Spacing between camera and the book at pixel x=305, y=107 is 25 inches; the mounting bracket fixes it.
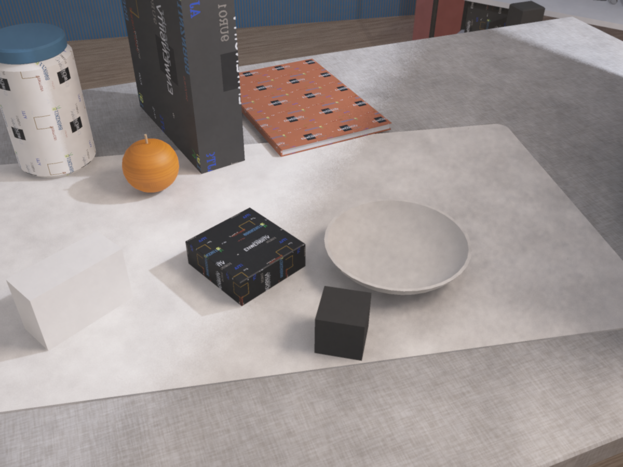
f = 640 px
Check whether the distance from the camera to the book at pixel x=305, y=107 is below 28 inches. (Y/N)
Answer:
Y
